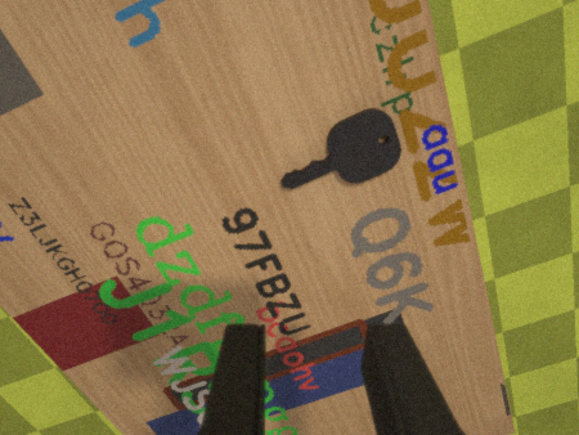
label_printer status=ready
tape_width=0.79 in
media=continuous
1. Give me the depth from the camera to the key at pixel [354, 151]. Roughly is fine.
6 in.
